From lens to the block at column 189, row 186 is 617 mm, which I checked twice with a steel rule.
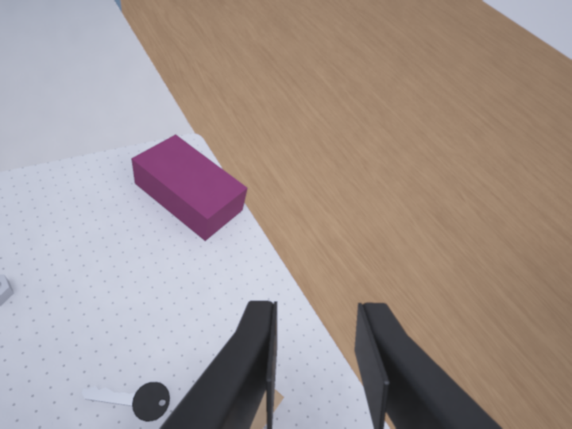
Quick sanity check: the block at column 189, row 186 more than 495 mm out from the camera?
yes

